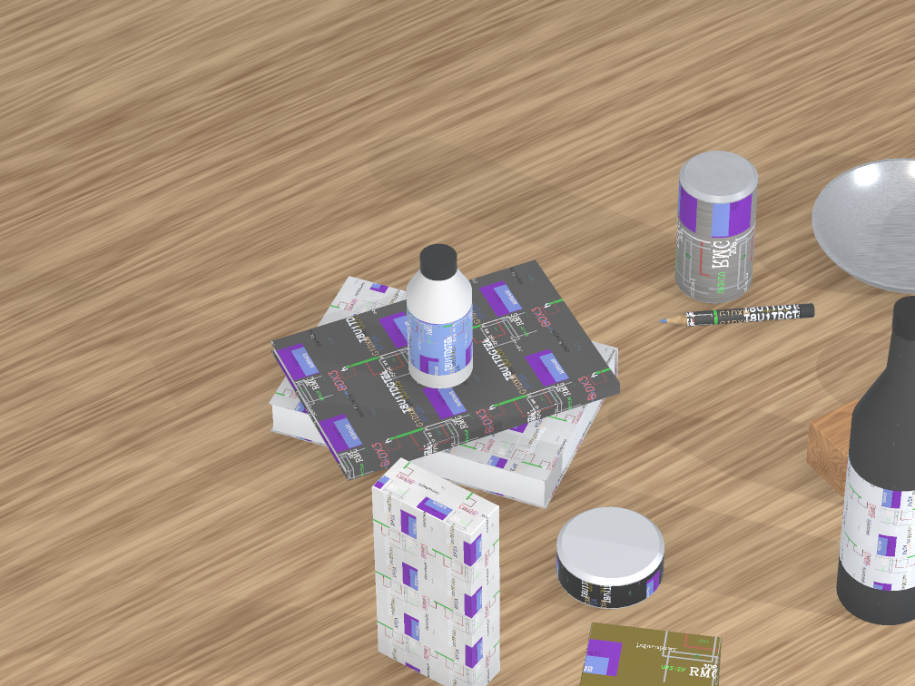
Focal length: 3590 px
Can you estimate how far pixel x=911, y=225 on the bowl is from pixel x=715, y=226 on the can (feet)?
0.7 ft
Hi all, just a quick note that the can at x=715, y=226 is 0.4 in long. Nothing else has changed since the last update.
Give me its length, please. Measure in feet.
I think there's been a mix-up: it looks like 0.4 ft, not 0.4 in.
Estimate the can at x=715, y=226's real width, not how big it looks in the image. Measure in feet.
0.2 ft
